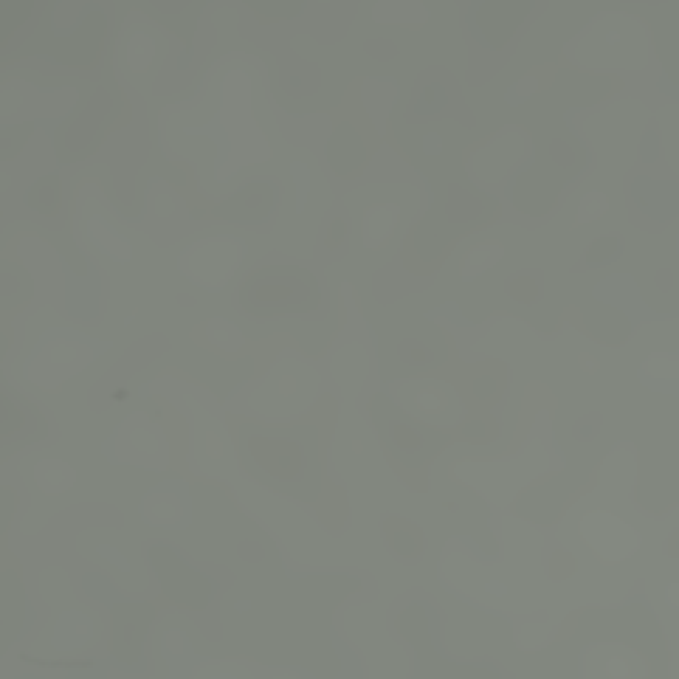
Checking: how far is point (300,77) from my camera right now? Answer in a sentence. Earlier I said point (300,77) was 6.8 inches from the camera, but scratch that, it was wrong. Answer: Point (300,77) sits 8 inches from the camera.
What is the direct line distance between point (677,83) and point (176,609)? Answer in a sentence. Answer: Measured in 3D, the distance from point (677,83) to point (176,609) is 4.8 inches.
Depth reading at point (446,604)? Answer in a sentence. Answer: Relative to the camera, point (446,604) sits at a depth of 8.9 inches.
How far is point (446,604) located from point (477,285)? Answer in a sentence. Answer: As the crow flies, point (446,604) to point (477,285) is 2.2 inches.
